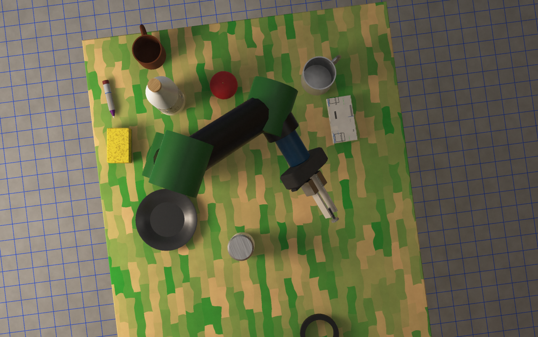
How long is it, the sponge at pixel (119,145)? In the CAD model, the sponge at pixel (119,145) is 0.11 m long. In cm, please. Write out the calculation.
True span = 11.0 cm (from the question)
There's nothing to calculate: the length is 11.0 cm.
